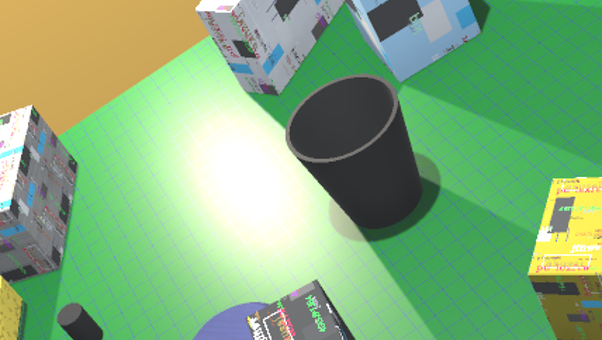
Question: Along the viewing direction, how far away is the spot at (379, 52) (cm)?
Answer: Around 98.9 centimetres

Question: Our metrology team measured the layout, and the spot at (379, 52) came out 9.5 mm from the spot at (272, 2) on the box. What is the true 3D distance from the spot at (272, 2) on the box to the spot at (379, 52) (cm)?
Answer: I think there's been a mix-up: it looks like 9.5 centimetres, not 9.5 mm.

